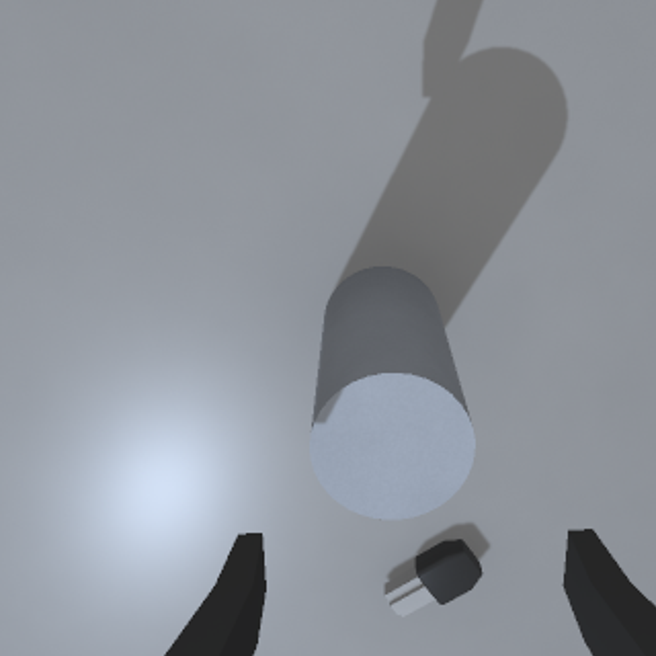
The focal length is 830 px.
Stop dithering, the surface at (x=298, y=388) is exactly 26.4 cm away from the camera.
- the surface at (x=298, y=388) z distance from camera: 26.4 cm
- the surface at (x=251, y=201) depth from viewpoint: 24.5 cm
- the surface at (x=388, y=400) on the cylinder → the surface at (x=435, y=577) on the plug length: 12.2 cm
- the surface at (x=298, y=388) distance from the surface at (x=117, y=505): 7.6 cm
